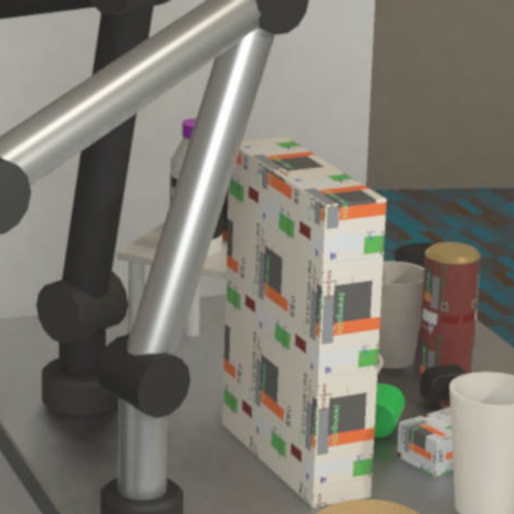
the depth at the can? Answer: 2.16 metres
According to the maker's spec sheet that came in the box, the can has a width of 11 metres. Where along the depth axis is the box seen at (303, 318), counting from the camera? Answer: 1.9 metres
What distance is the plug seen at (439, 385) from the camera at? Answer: 2.13 metres
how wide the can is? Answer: I think there's been a mix-up: it looks like 0.05 metres, not 11 metres.
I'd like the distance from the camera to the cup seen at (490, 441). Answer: 1.88 metres
